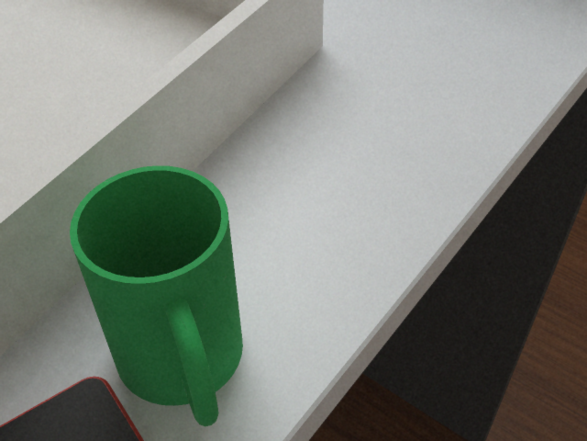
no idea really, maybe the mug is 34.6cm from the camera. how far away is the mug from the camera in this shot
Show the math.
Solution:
Real size: about 6.3 cm
Endpoints: (93, 305), (235, 289)
Apparent size = sqrt((235 - 93)^2 + (305 - 289)^2) = 143 px
Focal length: about 740 px
Depth = focal length * real size / apparent size = 740 * 6.3 / 143 = 32.6 cm
